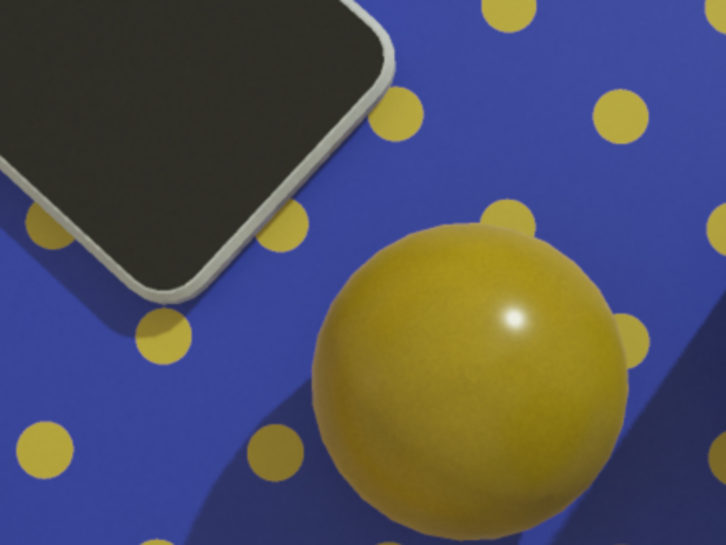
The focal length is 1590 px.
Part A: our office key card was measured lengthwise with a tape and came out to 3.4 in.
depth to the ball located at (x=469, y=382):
10.2 in
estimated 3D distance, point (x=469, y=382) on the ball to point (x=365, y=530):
2.6 in
